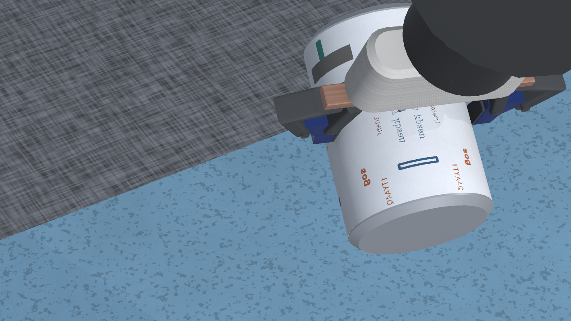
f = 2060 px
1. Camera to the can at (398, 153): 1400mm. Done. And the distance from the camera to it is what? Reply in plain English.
From what you told me, 1400mm.
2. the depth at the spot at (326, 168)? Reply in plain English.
The depth is 1707mm.
